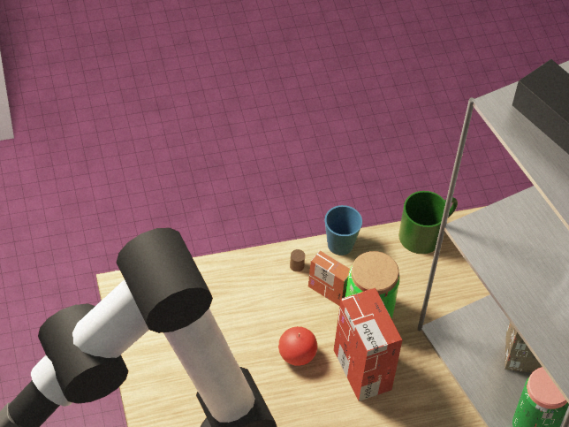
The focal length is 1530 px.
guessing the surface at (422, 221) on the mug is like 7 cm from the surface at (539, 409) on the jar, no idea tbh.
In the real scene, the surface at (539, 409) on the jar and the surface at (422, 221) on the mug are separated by 50 cm, point to point.
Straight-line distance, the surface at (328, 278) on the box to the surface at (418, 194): 24 cm.
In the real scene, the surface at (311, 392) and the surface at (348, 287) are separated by 19 cm, point to point.
